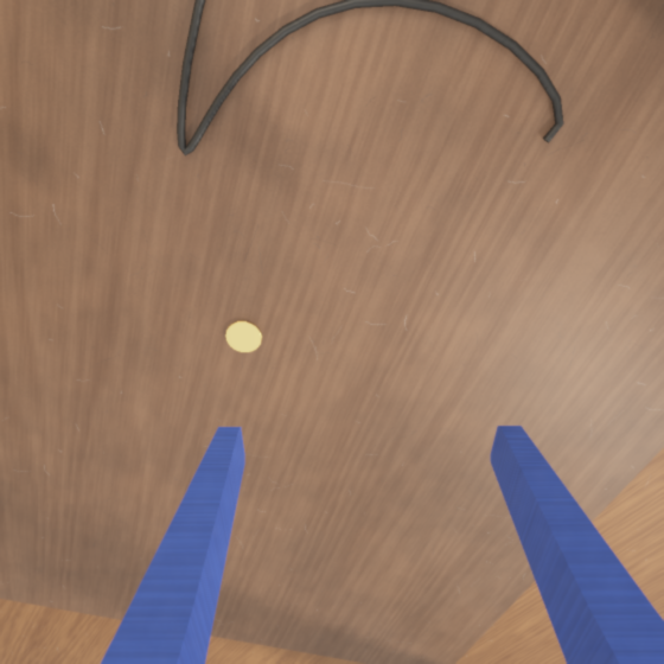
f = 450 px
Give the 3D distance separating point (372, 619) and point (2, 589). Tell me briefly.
That's roughly 0.3 meters.

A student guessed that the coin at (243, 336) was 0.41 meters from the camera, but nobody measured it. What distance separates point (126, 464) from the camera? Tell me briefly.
Somewhere near 0.292 meters.

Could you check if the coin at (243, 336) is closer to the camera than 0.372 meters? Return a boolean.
true

